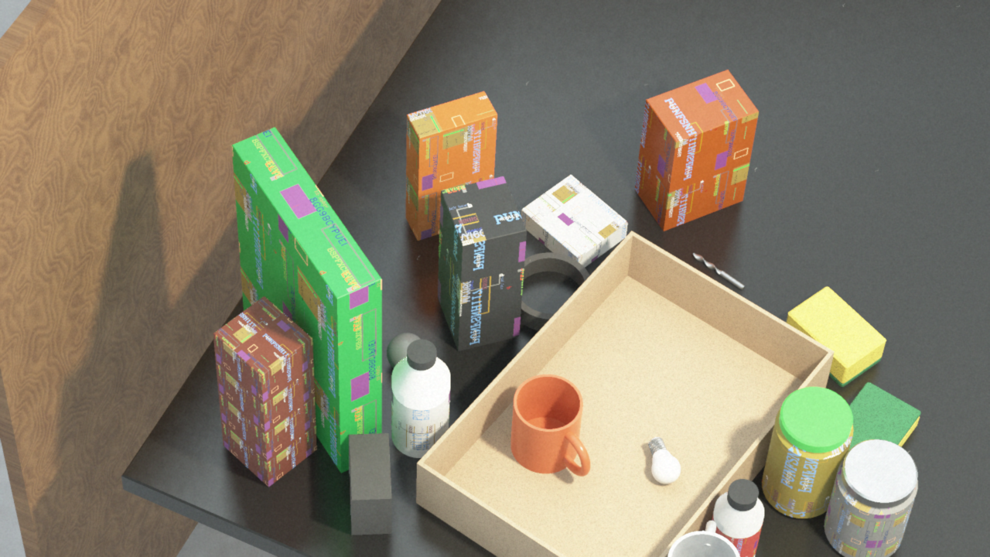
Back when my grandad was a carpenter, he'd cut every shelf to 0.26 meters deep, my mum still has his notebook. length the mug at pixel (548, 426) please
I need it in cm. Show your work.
Distance from the camera ≈ 263.8 cm
Edges: (550, 374), (550, 473)
Apparent size = 473 - 374 = 99 px
Focal length ≈ 2540 px
Real size = distance from the camera × apparent size / focal length = 263.8 × 99 / 2540 = 10.3 cm
